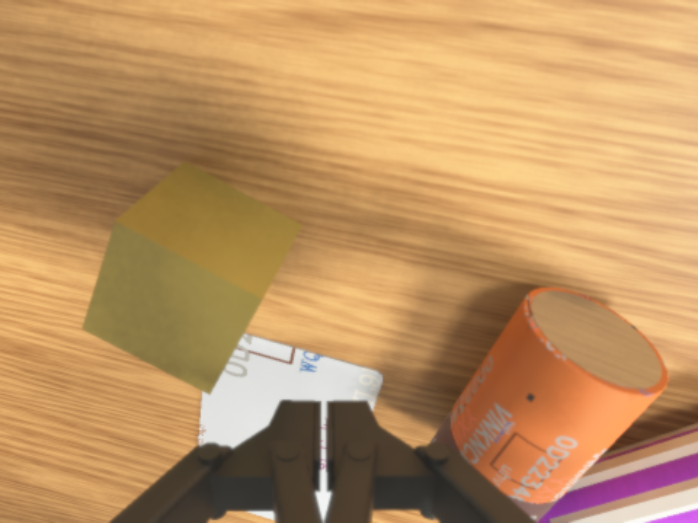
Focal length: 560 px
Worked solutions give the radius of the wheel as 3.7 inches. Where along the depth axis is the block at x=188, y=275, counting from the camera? 4.5 inches
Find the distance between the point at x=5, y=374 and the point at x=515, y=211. 7.1 inches
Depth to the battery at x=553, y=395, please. 4.6 inches
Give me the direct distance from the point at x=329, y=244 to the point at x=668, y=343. 3.5 inches
